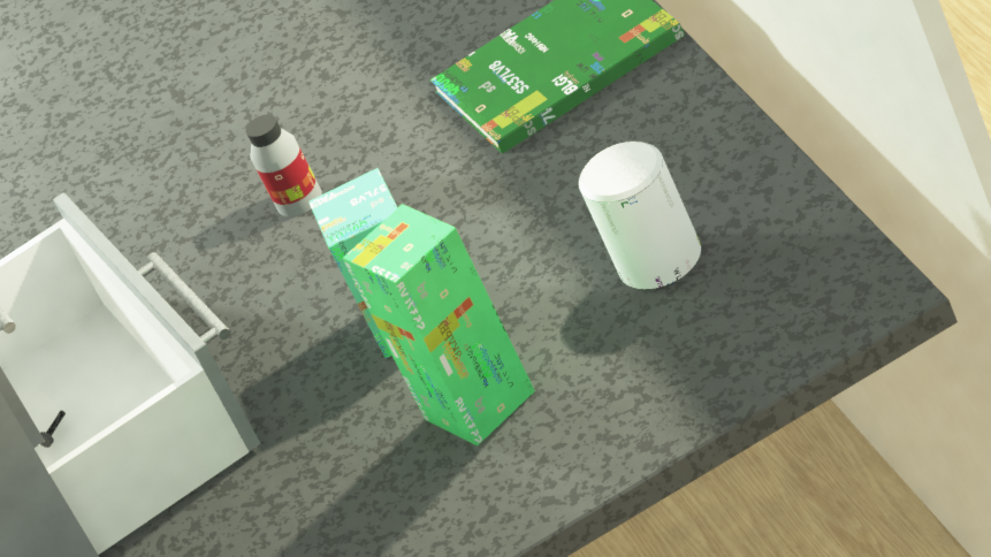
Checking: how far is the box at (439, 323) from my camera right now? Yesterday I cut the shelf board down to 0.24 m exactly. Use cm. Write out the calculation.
Actual size ≈ 20.3 cm
Opposite edges: (386, 219), (494, 429)
Size in pixels = √((494 - 386)² + (429 - 219)²) = 236 px
Focal length ≈ 3920 px
Depth = focal length × actual size / size in pixels = 3920 × 20.3 / 236 = 337.2 cm
